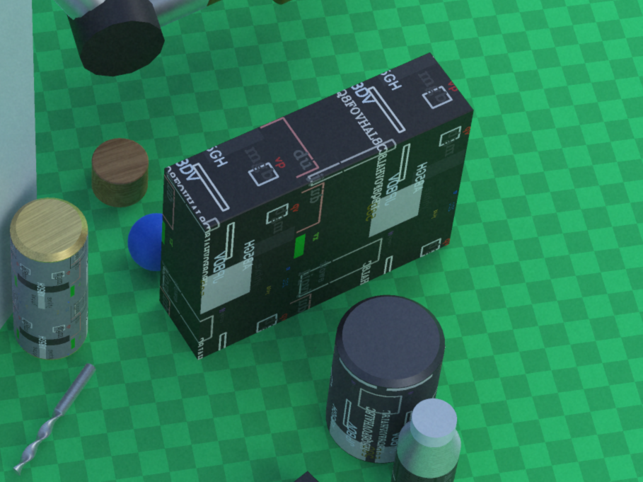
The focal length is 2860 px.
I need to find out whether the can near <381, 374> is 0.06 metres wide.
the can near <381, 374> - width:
0.07 metres
